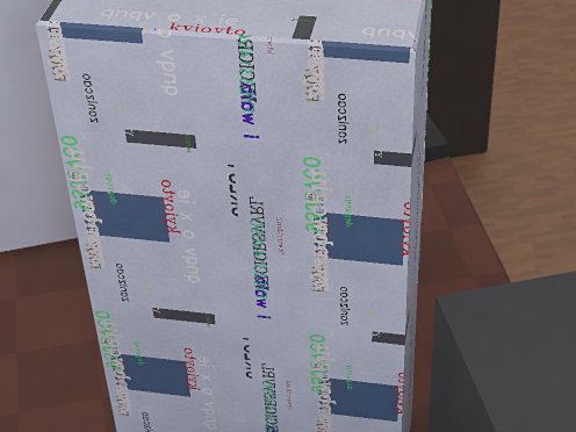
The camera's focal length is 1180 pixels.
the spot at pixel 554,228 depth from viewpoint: 73.3 inches
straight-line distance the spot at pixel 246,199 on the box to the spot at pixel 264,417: 3.2 inches
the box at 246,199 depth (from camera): 11.3 inches
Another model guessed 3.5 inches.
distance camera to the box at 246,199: 11.3 inches
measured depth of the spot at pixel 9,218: 17.5 inches
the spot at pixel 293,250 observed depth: 11.6 inches
